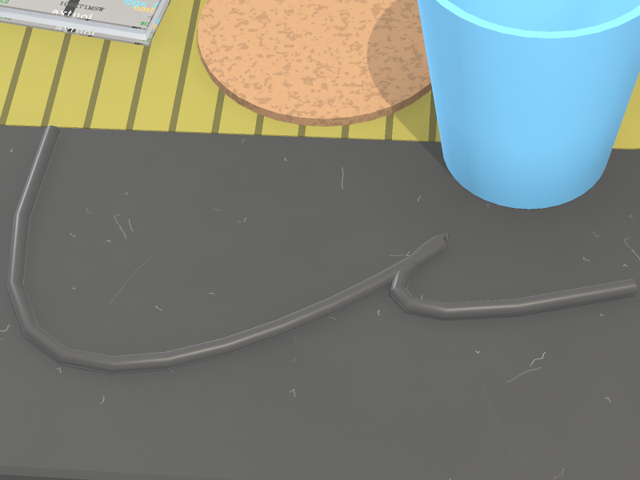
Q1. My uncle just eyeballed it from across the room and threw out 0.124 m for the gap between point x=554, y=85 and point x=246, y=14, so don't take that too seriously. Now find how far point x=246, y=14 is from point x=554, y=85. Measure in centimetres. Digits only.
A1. 16.6

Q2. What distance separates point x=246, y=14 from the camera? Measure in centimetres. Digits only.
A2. 66.5

